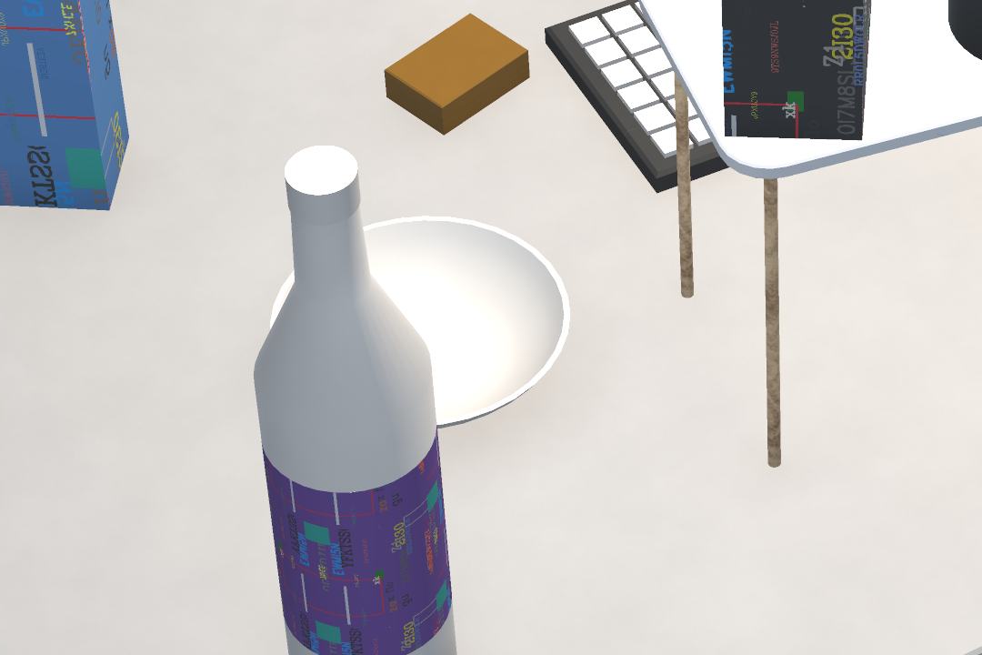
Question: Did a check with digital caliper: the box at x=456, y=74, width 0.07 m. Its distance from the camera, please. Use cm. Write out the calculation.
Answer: Actual span = 7.0 cm (your figure)
Opposite edges: (404, 108), (509, 38)
Apparent span = √((509 − 404)² + (108 − 38)²) = 126 px
Focal length ≈ 4530 px
Distance = focal length × actual span / apparent span = 4530 × 7.0 / 126 = 251.7 cm
